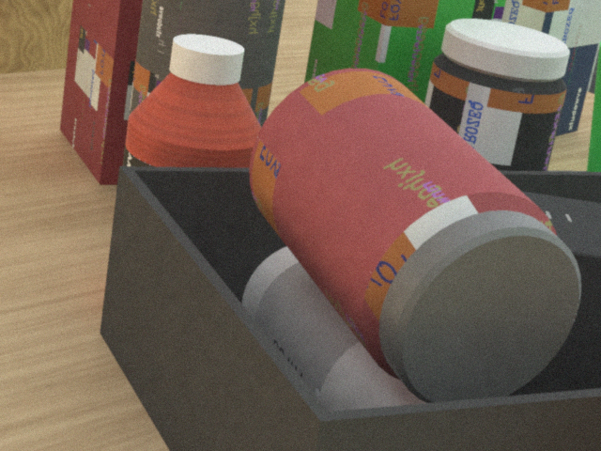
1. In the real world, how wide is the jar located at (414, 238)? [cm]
7.2
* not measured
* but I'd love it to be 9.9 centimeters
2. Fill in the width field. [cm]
7.2
